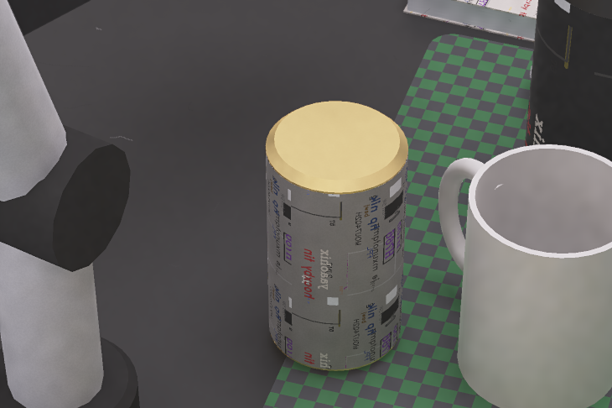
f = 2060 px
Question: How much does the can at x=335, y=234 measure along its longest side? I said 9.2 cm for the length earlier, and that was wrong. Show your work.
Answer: Distance ≈ 99.1 cm
Opposite edges: (337, 101), (337, 370)
Size in the image = 370 - 101 = 269 px
Physical size = distance * size in the image / focal length = 99.1 * 269 / 2060 = 12.9 cm
